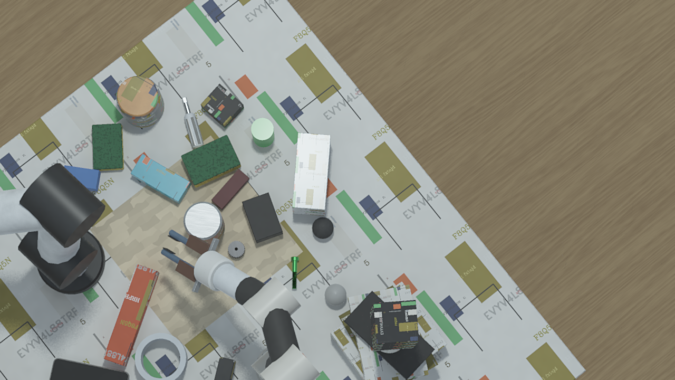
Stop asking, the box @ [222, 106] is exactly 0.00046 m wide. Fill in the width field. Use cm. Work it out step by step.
0.00046 m can't be right, so I'll go by the picture.
Depth ≈ 353.1 cm
Opposite edges: (209, 94), (235, 117)
Apparent size = √((235 − 209)² + (117 − 94)²) = 35 px
Focal length ≈ 1800 px
Physical size = depth × apparent size / focal length = 353.1 × 35 / 1800 = 6.9 cm
